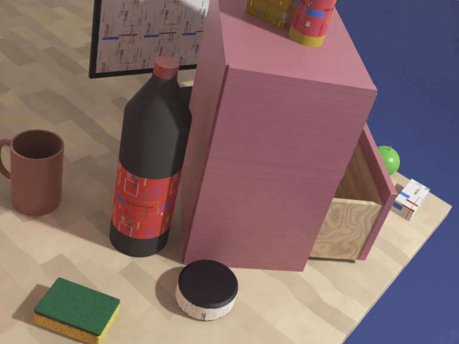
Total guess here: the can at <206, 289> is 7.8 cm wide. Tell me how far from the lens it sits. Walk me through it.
Physical span ≈ 8.3 cm
Opposite edges: (177, 281), (235, 299)
Span in pixels = √((235 - 177)² + (299 - 281)²) = 61 px
Focal length ≈ 570 px
Depth = focal length · physical span / span in pixels = 570 · 8.3 / 61 = 77.6 cm
